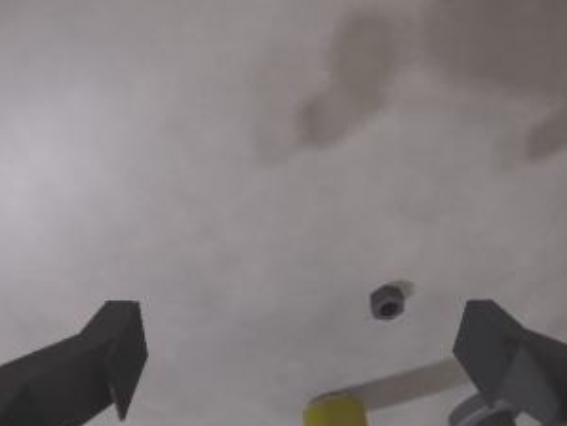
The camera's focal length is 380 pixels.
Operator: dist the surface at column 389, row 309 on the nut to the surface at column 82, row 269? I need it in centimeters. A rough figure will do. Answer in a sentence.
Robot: They're about 18cm apart.
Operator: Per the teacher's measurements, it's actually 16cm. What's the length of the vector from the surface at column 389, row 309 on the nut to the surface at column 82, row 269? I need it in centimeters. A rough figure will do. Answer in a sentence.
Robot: It comes to 16cm.
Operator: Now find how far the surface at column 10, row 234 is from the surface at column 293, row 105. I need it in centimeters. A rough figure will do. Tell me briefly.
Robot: 14cm
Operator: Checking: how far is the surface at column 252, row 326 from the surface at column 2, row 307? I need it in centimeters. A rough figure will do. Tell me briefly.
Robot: 15cm
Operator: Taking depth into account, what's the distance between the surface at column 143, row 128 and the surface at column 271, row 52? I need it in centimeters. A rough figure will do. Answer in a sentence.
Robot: It comes to 5cm.
